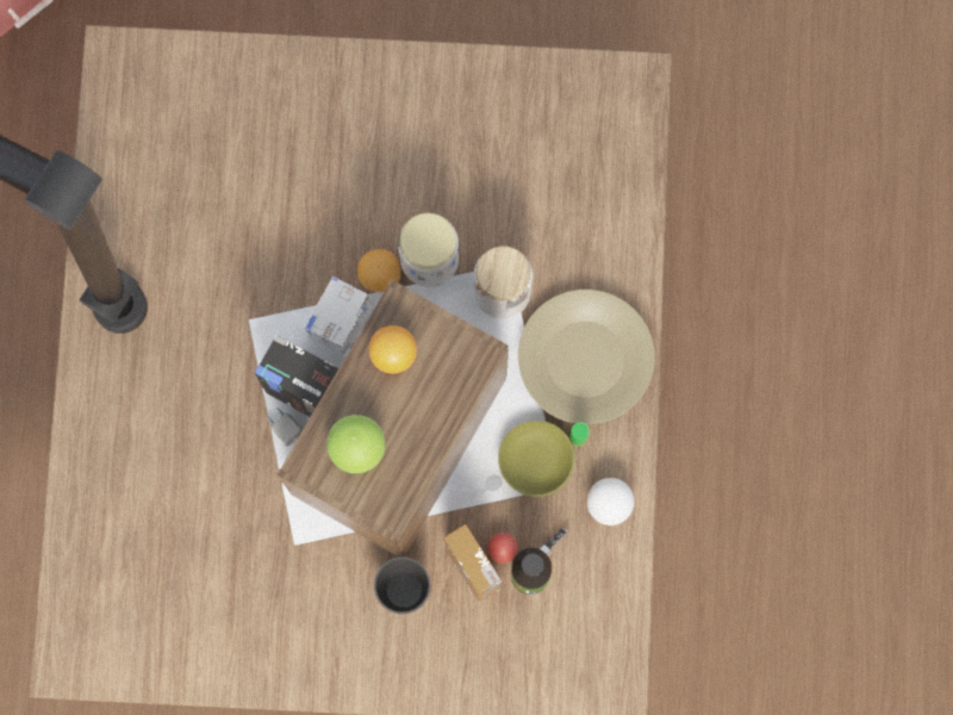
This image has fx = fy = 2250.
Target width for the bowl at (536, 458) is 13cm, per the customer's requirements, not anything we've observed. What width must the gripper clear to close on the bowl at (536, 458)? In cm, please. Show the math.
Depth: about 324.5 cm
Endpoints: (498, 458), (573, 458)
Size in pixels = 573 - 498 = 75 px
Physical size = depth * size in pixels / focal length = 324.5 * 75 / 2250 = 10.8 cm
